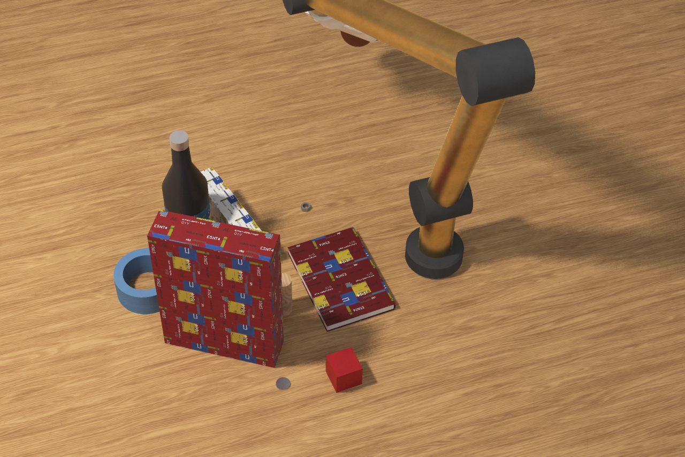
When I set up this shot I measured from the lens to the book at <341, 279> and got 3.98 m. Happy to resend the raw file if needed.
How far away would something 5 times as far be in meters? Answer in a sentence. That comes to 19.9 m.
